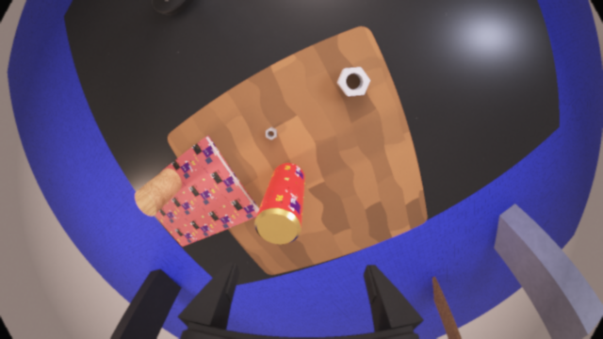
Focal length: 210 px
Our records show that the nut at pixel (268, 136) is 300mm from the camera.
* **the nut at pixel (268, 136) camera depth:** 300mm
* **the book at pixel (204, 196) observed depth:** 345mm
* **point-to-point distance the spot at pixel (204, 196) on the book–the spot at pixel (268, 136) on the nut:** 165mm
